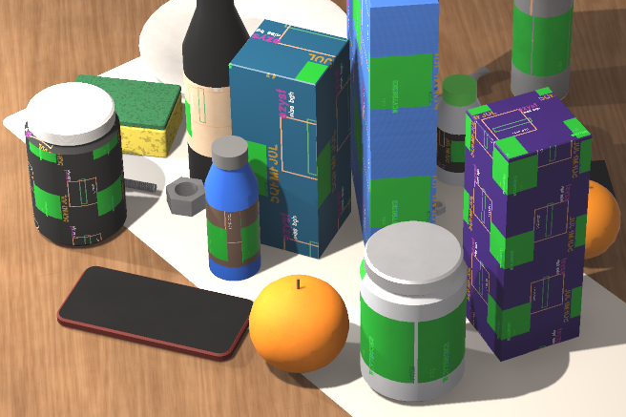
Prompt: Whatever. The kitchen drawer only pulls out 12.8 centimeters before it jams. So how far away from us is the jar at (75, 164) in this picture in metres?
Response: 2.16

